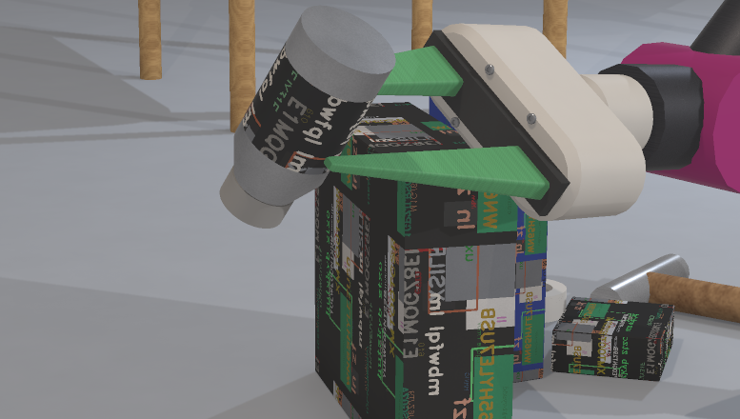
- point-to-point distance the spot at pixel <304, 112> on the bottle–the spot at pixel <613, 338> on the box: 46.8 cm
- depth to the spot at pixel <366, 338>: 99.8 cm
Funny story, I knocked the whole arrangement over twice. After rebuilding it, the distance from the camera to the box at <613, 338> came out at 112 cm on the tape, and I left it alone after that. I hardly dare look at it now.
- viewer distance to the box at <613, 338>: 112 cm
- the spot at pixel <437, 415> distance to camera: 93.6 cm
